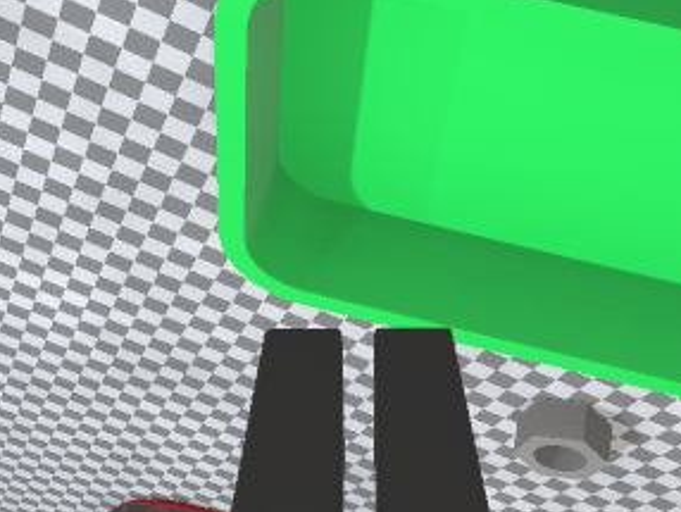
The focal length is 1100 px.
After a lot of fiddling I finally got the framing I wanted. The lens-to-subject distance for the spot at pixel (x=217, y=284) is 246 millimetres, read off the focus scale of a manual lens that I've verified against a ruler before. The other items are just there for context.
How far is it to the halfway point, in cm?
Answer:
12.3 cm.
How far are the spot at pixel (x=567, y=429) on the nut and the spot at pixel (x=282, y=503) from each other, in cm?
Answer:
17.7 cm.
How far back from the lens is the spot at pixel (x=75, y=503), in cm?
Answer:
37.8 cm.
